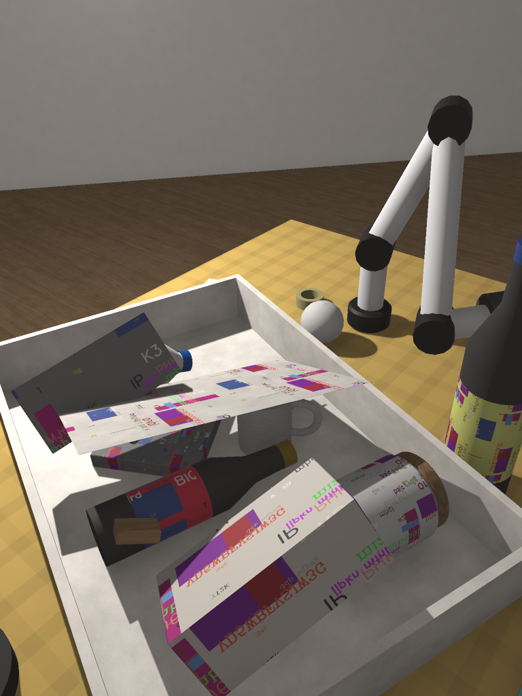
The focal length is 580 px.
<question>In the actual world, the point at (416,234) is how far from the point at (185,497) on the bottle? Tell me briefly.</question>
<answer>Just about 104.4 in.</answer>
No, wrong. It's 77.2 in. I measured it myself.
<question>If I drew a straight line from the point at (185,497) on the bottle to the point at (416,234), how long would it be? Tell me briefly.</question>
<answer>77.2 in</answer>
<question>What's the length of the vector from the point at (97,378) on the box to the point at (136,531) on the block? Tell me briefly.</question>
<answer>5.5 in</answer>
